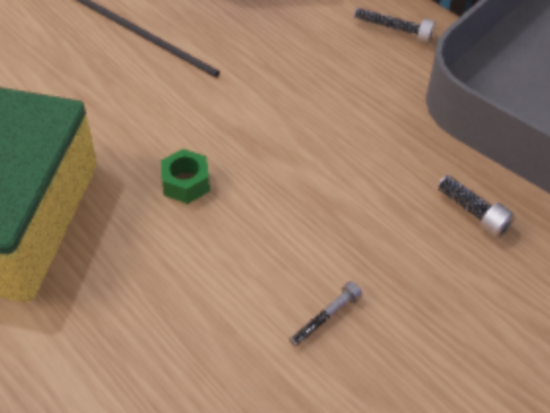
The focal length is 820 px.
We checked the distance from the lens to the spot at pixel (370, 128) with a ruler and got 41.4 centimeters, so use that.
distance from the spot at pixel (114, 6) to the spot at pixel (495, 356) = 28.7 centimeters.
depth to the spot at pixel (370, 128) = 41.4 centimeters.
